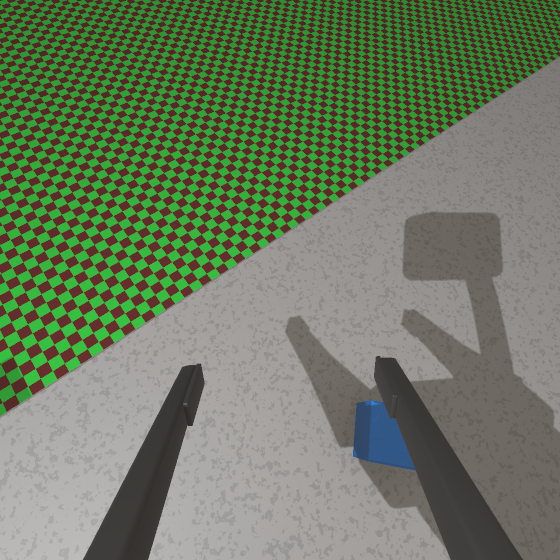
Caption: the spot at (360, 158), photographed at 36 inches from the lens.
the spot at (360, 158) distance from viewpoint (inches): 36
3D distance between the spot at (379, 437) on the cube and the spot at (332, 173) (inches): 33
